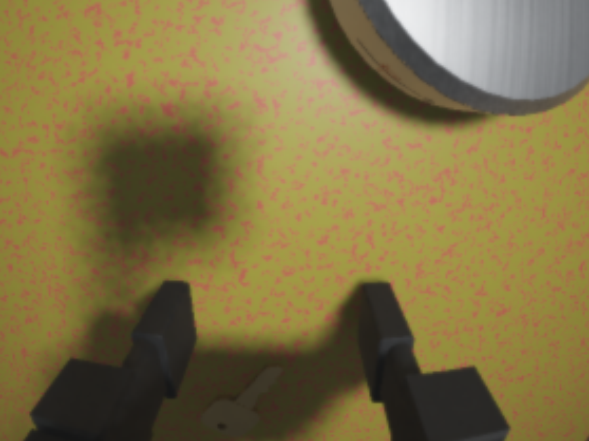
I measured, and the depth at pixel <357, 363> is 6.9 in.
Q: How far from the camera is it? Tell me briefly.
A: The distance from the camera to pixel <357, 363> is 6.9 in.
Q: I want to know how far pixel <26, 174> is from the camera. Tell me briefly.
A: Pixel <26, 174> is at a depth of 5.5 in.
